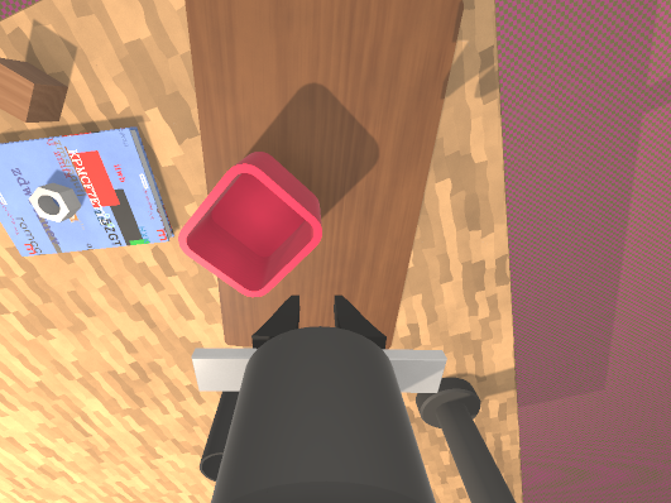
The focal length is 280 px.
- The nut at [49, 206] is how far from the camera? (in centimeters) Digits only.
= 25.4
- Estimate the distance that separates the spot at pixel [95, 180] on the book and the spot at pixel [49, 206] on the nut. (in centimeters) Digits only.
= 5.6
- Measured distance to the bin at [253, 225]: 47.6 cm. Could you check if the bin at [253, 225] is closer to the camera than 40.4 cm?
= no
